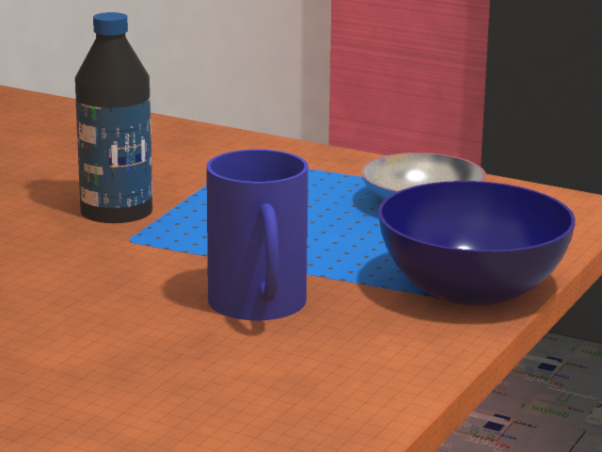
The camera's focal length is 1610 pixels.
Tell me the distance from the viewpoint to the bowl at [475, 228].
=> 1369 millimeters.
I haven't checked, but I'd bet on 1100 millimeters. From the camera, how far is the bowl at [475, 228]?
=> 1369 millimeters.
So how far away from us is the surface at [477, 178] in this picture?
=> 1498 millimeters.
